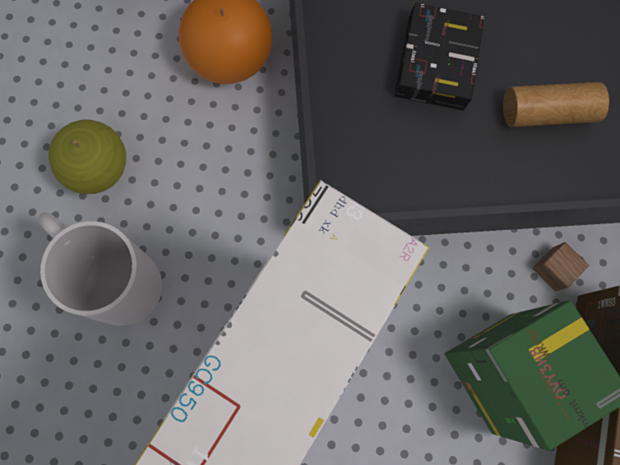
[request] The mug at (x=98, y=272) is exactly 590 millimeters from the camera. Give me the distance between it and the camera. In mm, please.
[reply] 590 millimeters
